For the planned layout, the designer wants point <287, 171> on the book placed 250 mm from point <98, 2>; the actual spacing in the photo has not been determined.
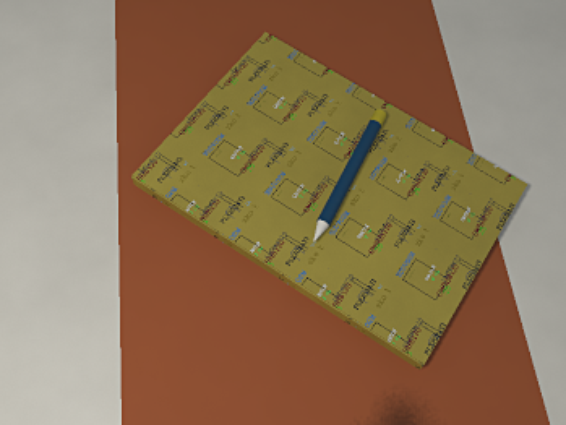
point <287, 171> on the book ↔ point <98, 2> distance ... 212 mm
